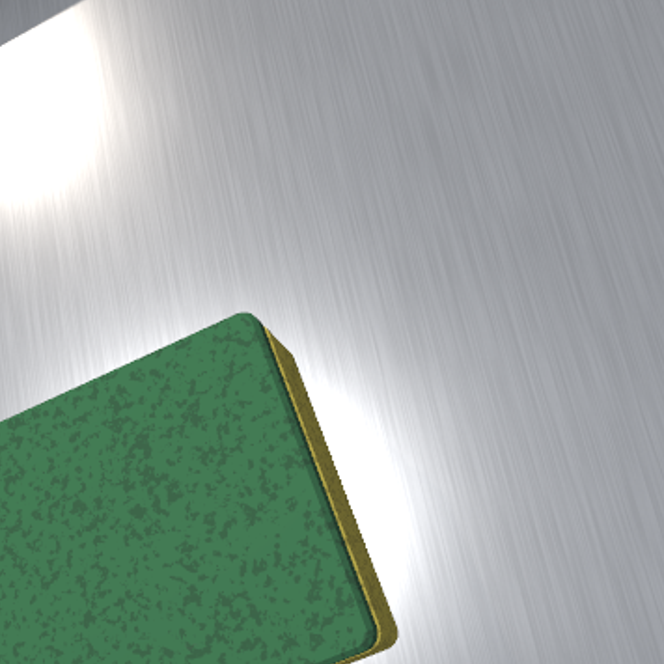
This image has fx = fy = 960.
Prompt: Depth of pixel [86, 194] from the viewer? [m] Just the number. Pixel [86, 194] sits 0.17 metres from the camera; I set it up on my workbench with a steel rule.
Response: 0.17

